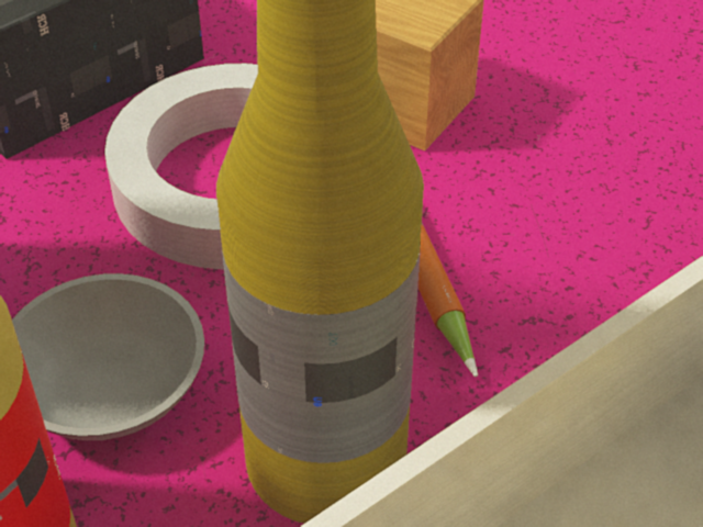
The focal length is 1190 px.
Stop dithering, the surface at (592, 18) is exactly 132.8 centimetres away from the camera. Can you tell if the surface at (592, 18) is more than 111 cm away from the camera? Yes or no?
yes
